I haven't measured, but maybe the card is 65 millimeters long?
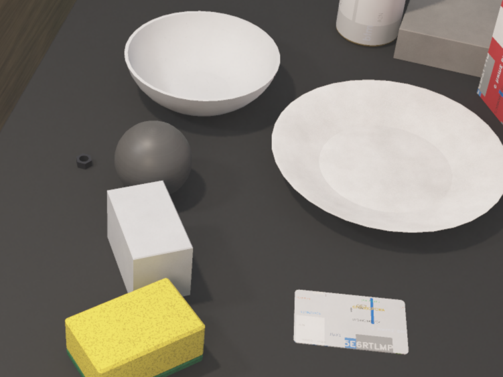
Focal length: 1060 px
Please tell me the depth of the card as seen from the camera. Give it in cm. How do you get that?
True size: about 8.5 cm
Edge pixels: (294, 316), (405, 327)
Apparent size = sqrt((405 - 294)^2 + (327 - 316)^2) = 112 px
Distance = focal length * true size / apparent size = 1060 * 8.5 / 112 = 80.4 cm
